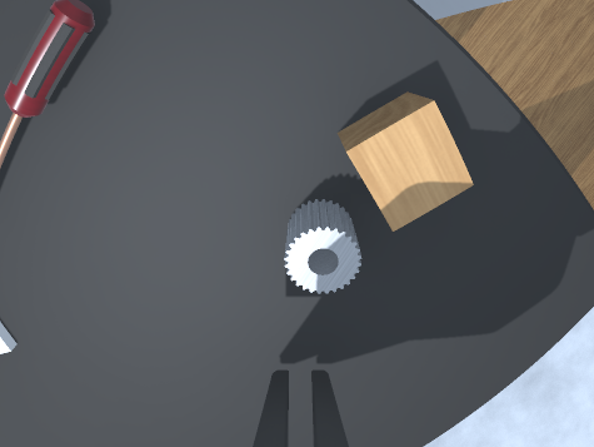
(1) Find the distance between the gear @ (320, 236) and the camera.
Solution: Around 10.2 cm
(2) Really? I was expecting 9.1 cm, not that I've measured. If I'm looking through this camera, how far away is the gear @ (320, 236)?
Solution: Around 10.2 cm
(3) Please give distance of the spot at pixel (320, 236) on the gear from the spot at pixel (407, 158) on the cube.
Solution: Around 3.1 cm
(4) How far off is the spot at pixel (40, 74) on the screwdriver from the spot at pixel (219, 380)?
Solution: Around 13.8 cm
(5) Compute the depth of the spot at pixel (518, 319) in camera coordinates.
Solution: Around 14.1 cm
